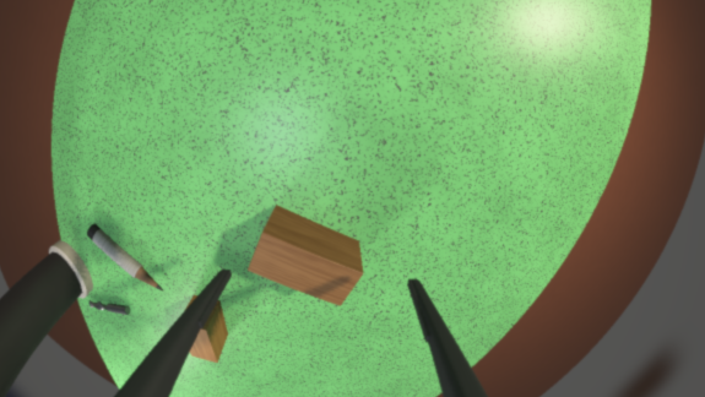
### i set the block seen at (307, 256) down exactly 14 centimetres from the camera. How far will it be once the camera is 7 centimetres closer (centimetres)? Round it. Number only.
7

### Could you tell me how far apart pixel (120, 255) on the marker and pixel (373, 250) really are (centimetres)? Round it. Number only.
21

